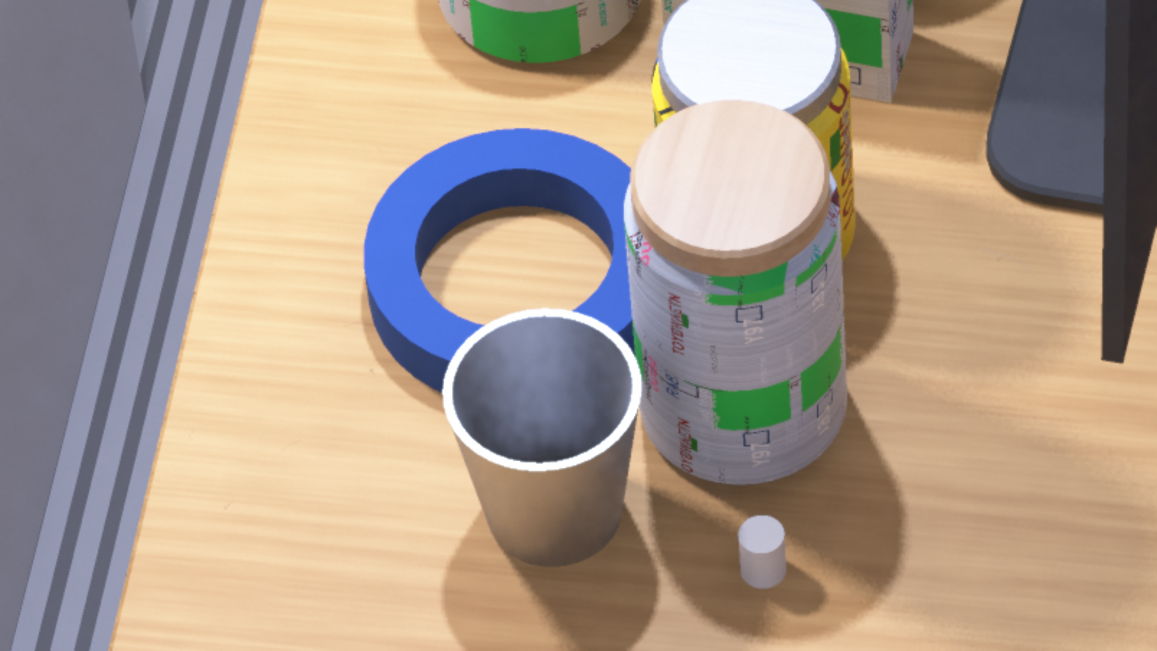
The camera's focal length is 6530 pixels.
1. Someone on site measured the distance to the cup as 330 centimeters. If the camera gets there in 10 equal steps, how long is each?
33 centimeters.
